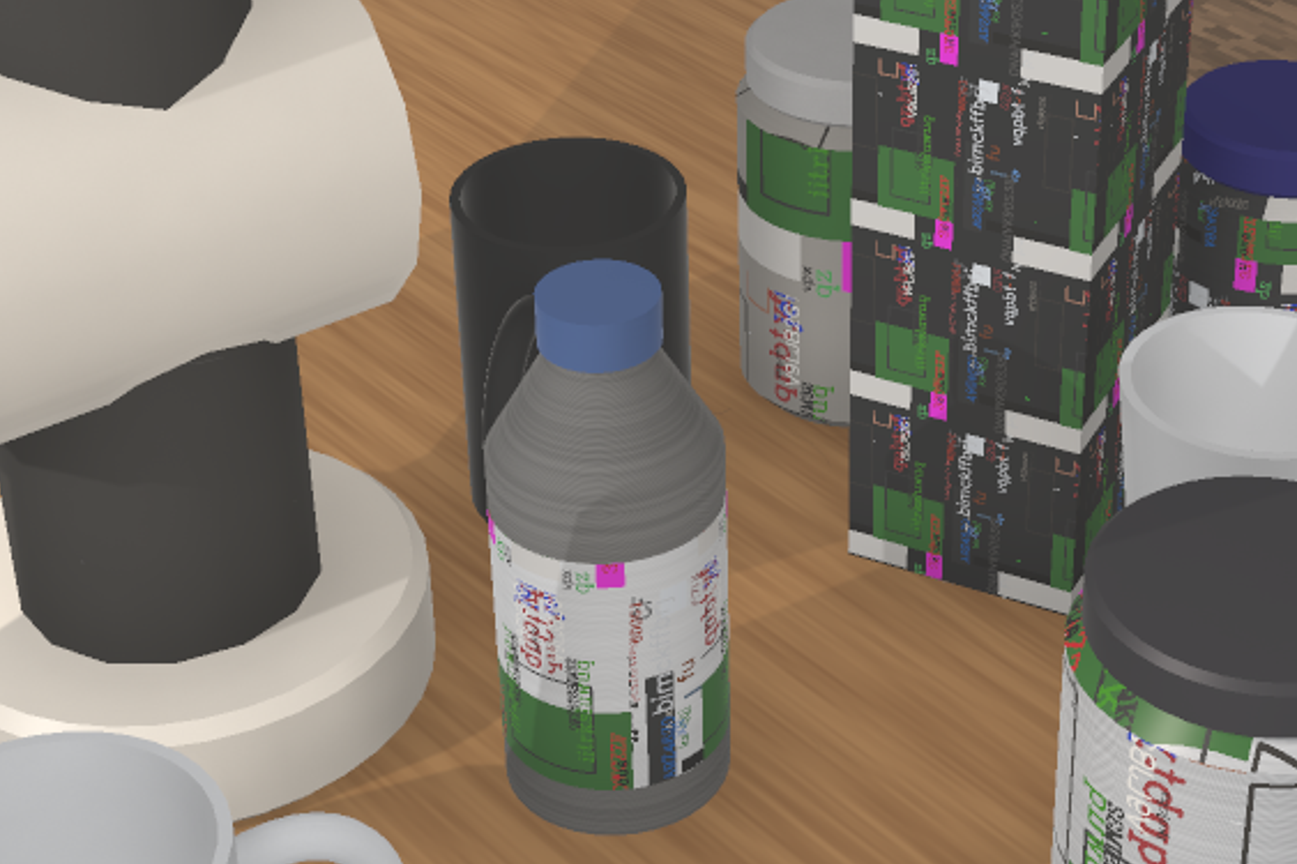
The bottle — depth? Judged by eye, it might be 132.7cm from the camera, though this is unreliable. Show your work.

Actual size ~ 5.7 cm
Edges: (491, 551), (726, 544)
Size in the image = sqrt((726 - 491)**2 + (551 - 544)**2) = 235 px
Focal length ~ 2780 px
Distance = focal length * actual size / size in the image = 2780 * 5.7 / 235 = 67.4 cm
